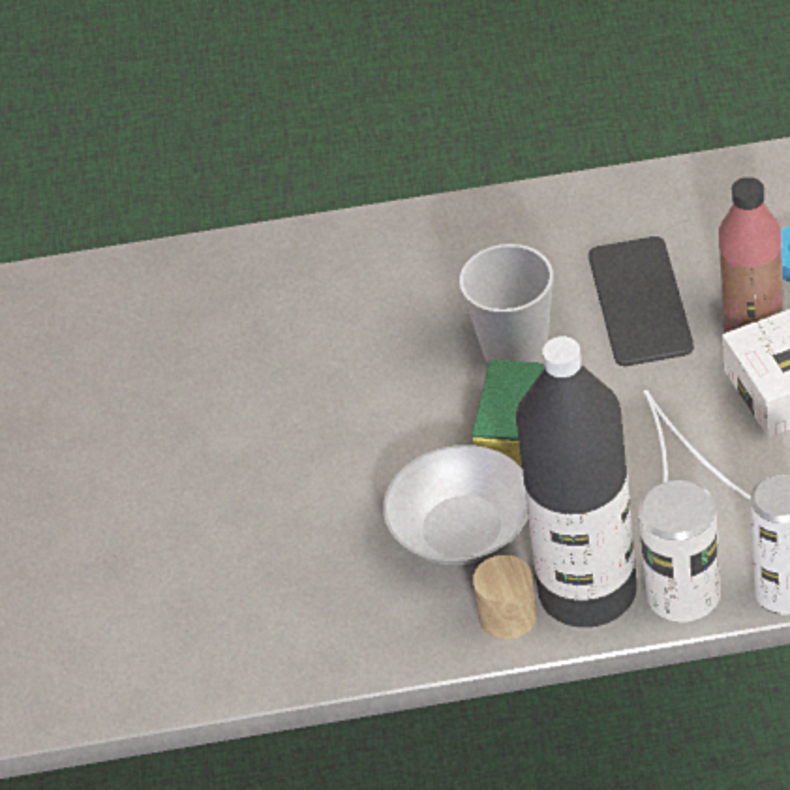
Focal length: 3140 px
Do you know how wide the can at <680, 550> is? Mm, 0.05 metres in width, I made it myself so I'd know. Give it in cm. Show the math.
Real span: about 5.0 cm (from the question)
There's nothing to calculate: the width is 5.0 cm.
